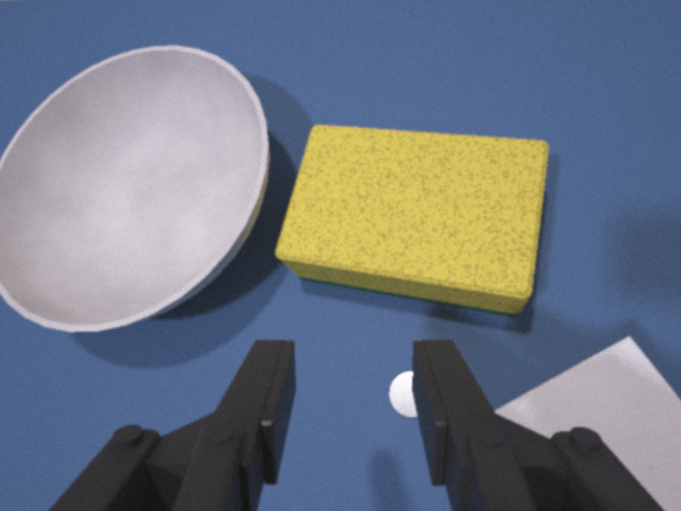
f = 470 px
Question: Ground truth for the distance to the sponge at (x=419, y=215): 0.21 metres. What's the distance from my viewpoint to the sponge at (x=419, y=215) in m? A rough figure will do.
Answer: 0.21

